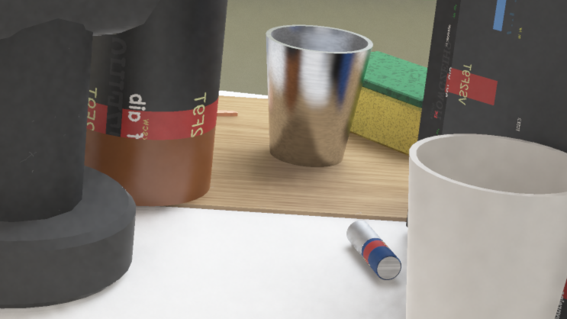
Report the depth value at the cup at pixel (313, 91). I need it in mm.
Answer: 956 millimetres
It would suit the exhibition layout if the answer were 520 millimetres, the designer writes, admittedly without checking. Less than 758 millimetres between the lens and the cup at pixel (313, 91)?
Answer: No
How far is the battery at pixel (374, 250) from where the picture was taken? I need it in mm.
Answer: 829 millimetres
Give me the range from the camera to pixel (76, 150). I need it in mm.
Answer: 768 millimetres
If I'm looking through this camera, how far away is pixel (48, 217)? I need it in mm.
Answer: 762 millimetres
